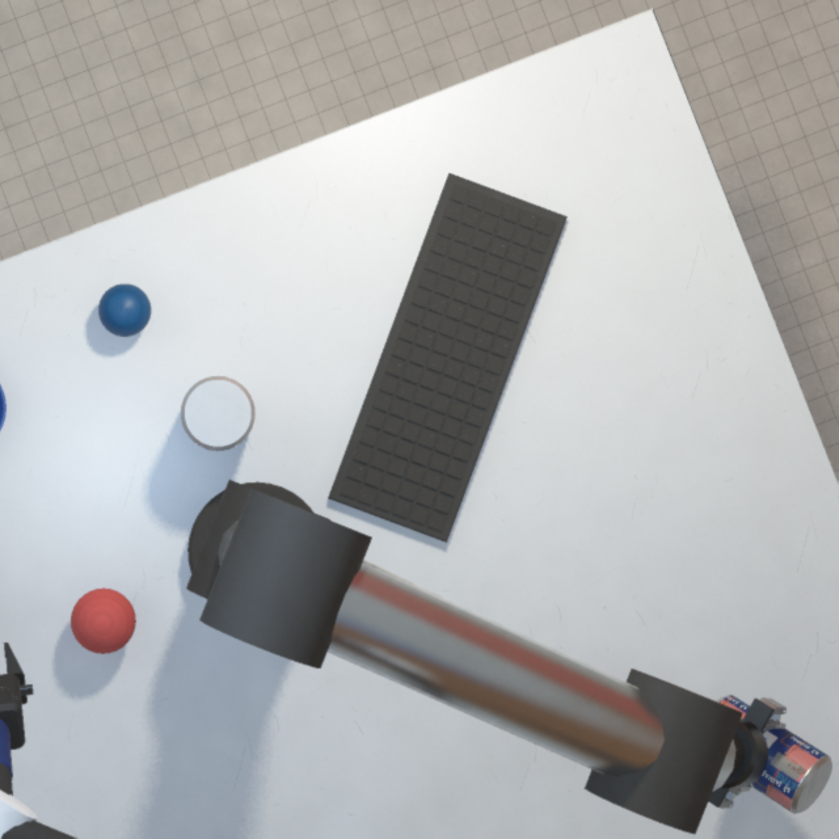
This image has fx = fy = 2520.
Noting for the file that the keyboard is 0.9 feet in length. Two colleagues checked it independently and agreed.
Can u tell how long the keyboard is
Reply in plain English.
The longest visible dimension of the keyboard is 0.9 feet.
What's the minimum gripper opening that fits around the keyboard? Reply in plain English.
The width of the keyboard is 0.3 feet.
